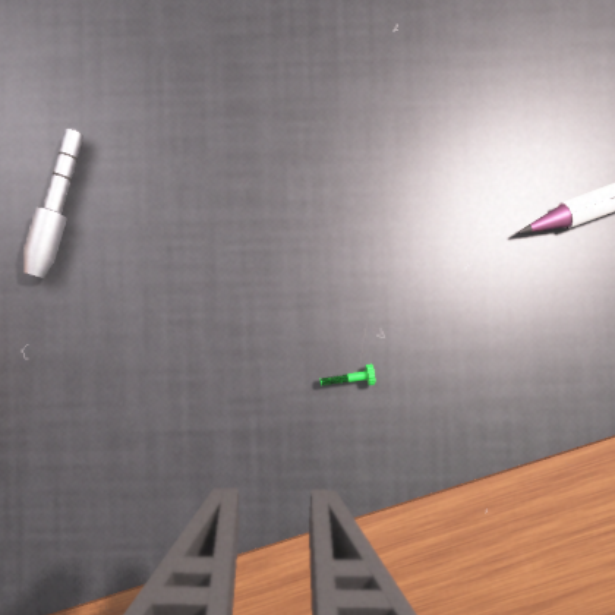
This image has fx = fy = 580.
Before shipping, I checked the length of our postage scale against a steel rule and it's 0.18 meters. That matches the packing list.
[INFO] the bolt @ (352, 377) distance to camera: 0.2 meters
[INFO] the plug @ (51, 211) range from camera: 0.195 meters
